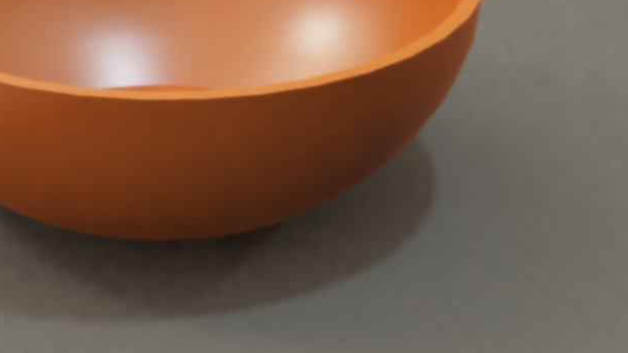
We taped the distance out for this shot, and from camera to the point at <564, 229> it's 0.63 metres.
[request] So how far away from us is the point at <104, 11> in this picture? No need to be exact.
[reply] 0.67 metres
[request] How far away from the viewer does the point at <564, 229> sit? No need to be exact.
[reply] 0.63 metres
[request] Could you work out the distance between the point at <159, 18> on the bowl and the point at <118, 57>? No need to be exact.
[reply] 0.01 metres
